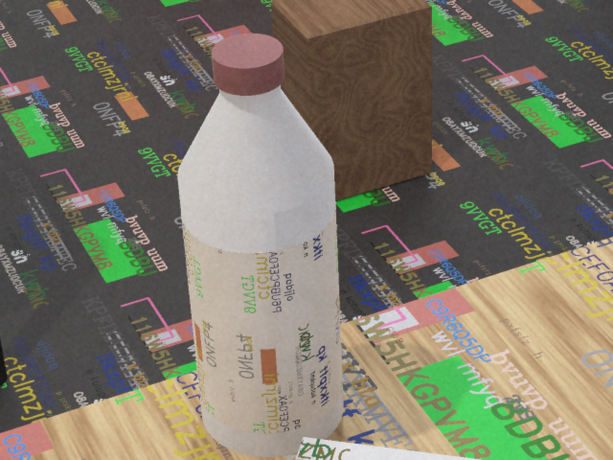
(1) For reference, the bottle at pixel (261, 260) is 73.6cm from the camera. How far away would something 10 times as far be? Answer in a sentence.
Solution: Going by the figure you gave, it's 736cm.
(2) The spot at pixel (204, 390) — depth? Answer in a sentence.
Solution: The depth at the spot at pixel (204, 390) is 80.2cm.
